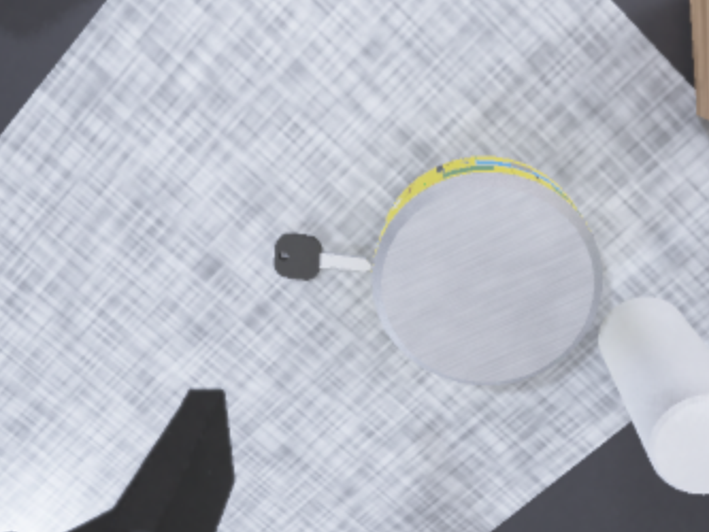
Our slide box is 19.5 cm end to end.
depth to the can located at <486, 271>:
23.5 cm
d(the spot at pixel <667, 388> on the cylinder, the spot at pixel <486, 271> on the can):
7 cm
